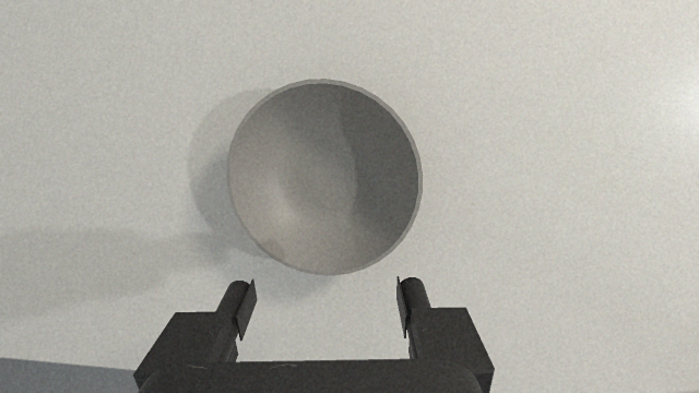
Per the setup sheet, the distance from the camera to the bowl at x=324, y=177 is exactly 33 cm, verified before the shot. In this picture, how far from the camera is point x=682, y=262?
31.1 cm
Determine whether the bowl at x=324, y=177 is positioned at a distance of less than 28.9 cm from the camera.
No
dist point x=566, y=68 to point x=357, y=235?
23.9 cm
